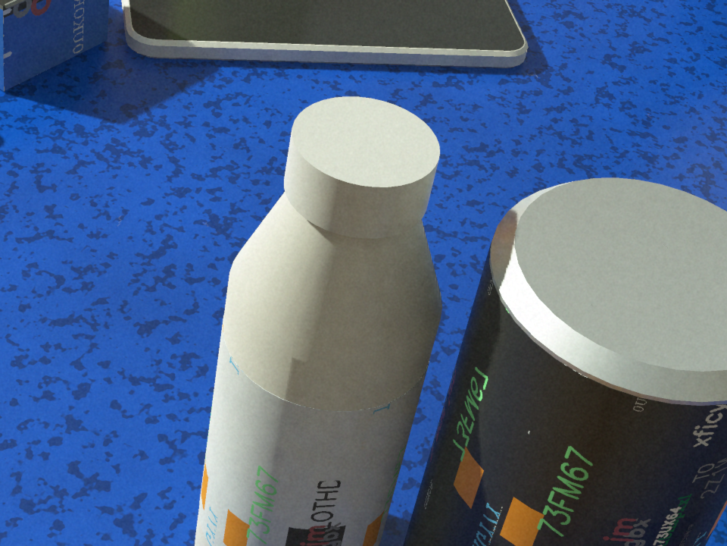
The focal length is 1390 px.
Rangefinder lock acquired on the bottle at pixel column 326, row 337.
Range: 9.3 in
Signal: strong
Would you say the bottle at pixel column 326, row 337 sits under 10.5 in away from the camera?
Yep
